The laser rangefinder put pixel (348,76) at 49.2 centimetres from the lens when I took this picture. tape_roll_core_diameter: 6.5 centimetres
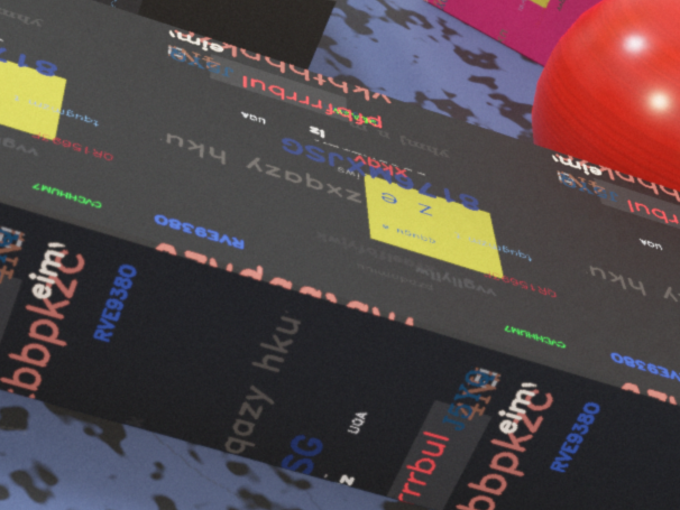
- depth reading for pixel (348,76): 49.2 centimetres
